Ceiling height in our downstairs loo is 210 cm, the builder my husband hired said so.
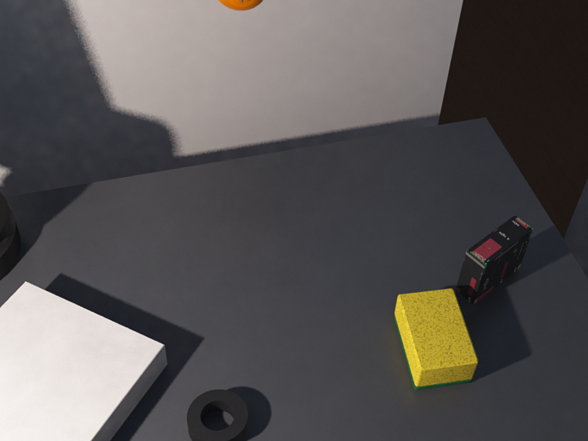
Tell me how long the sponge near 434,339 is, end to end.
around 10.1 cm
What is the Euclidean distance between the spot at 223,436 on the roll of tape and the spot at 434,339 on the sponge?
around 22.9 cm
